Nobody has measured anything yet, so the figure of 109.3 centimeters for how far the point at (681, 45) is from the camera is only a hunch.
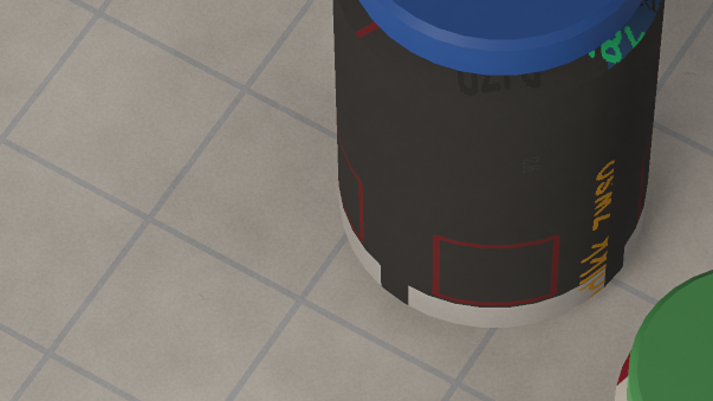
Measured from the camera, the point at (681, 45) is 114.9 centimeters away.
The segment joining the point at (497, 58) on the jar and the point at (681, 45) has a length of 17.3 centimeters.
